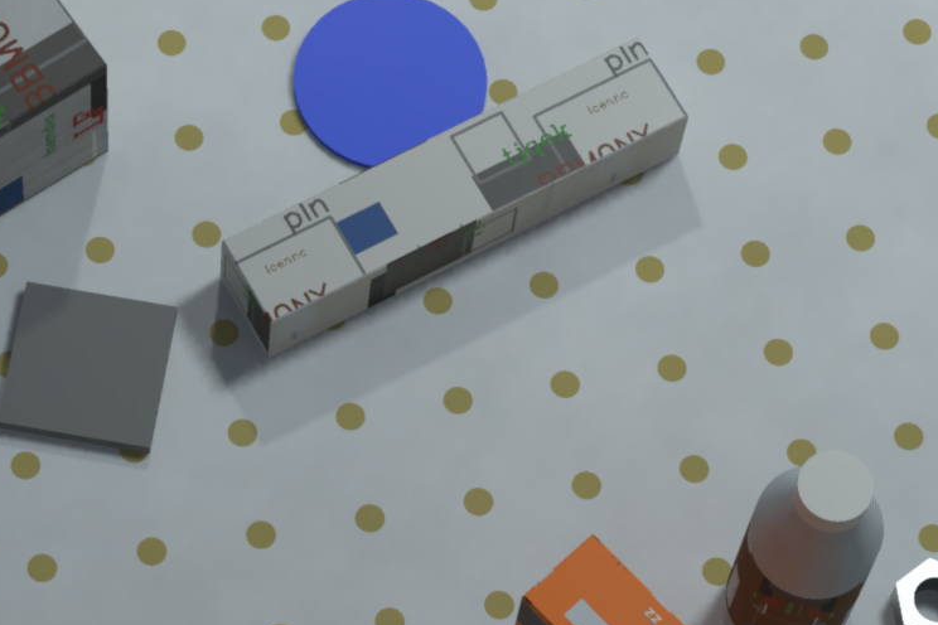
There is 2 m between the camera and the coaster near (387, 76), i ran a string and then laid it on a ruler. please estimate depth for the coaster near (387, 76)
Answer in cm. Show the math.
Depth ~ 200.0 cm (given)
There's nothing to calculate: the depth is 200.0 cm.
